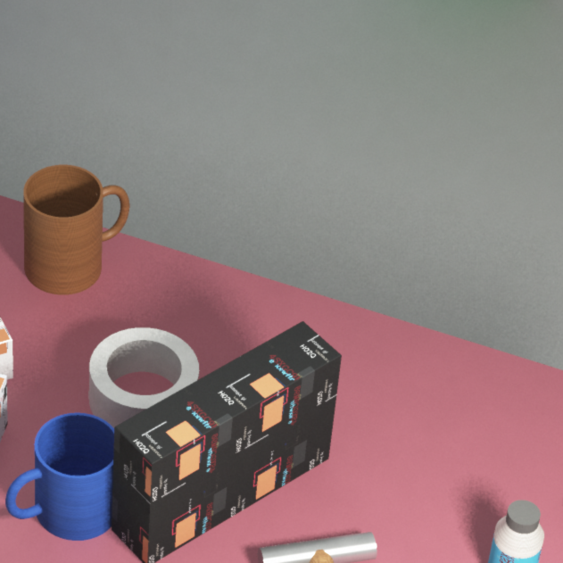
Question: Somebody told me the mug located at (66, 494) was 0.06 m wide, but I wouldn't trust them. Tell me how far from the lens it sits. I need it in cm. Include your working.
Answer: Actual size ≈ 8.8 cm
Edge pixels: (19, 475), (112, 477)
Apparent size = √((112 - 19)² + (477 - 475)²) = 93 px
Focal length ≈ 2370 px
Distance from the camera = focal length × actual size / apparent size = 2370 × 8.8 / 93 = 224.3 cm
